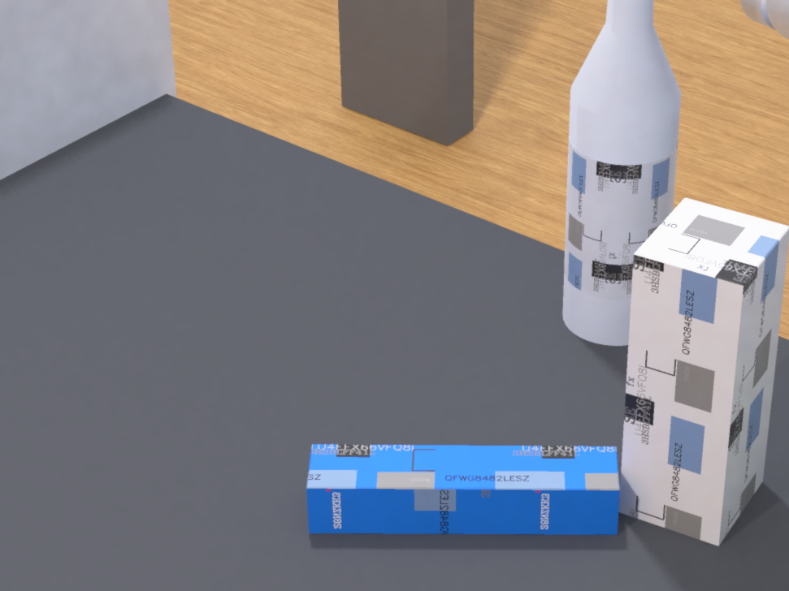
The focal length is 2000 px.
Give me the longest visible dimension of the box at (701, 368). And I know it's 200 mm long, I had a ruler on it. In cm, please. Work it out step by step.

True size ≈ 20.0 cm, as given
There's nothing to calculate: the length is 20.0 cm.
